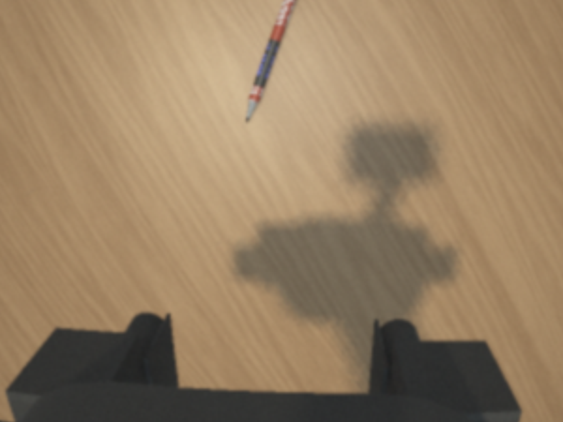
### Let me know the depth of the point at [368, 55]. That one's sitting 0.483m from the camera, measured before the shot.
0.483m

